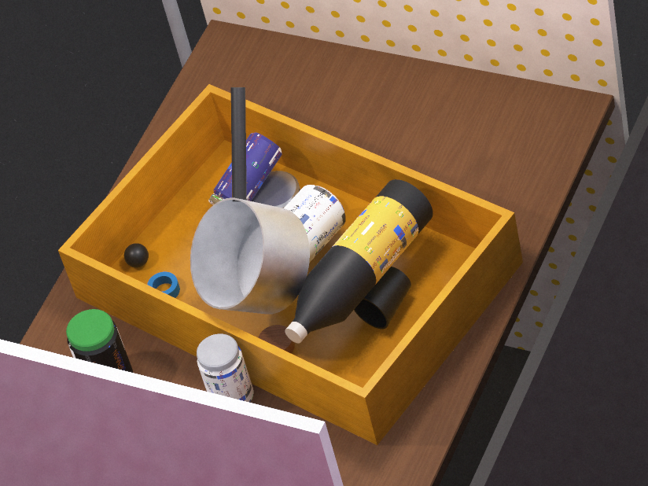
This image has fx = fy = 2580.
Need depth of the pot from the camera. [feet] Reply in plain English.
The camera is 13.1 feet from the pot.
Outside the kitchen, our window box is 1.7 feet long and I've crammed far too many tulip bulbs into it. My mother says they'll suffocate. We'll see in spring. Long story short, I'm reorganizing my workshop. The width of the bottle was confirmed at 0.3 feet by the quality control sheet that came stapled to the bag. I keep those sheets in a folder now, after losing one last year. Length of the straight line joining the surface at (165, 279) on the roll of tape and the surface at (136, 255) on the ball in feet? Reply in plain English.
It comes to 0.2 feet.
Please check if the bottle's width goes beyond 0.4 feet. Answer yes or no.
No
